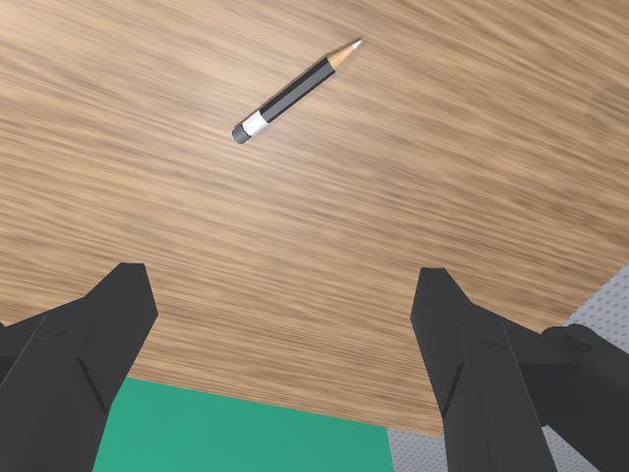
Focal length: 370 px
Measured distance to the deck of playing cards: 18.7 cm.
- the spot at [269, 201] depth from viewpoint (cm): 29.1
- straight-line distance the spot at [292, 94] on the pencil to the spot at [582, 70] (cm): 18.9
